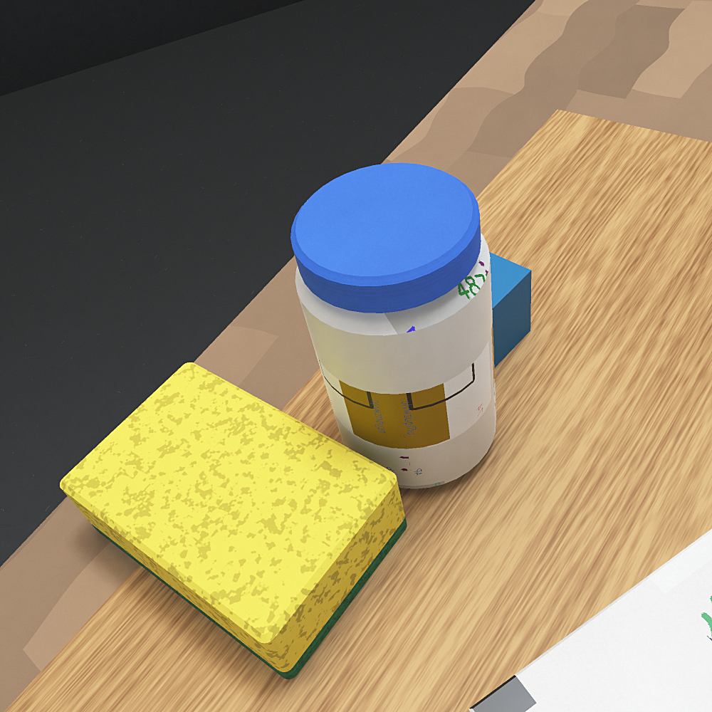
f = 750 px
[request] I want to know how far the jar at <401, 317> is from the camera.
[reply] The range from the camera to the jar at <401, 317> is 226 mm.
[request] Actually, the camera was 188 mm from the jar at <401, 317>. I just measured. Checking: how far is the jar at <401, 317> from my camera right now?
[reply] The jar at <401, 317> sits 188 mm from the camera.
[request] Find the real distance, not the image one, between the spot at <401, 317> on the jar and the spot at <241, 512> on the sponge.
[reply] The Euclidean distance from the spot at <401, 317> on the jar to the spot at <241, 512> on the sponge measures 77 mm.
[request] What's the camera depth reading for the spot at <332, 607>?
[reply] The spot at <332, 607> sits 215 mm from the camera.
